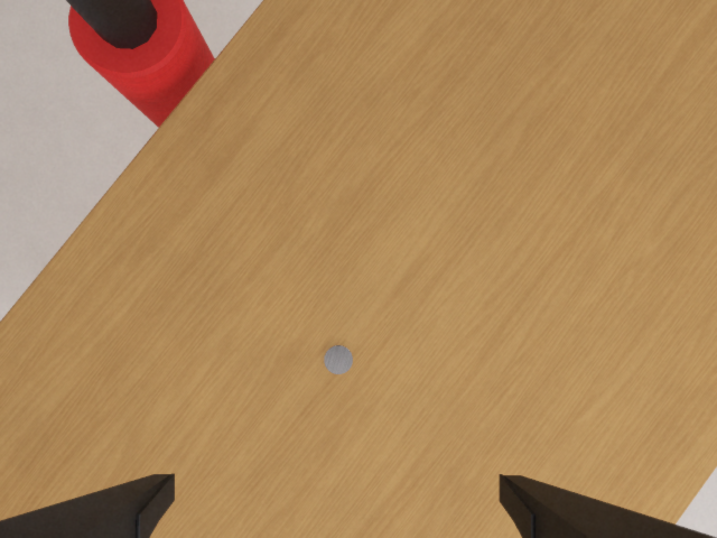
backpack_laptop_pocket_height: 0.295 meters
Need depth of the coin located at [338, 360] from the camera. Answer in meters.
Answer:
About 0.43 meters.
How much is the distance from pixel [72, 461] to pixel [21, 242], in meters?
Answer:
About 1.133 meters.
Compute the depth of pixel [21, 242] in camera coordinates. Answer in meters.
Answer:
About 1.353 meters.
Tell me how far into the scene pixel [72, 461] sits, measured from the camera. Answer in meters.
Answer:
About 0.422 meters.
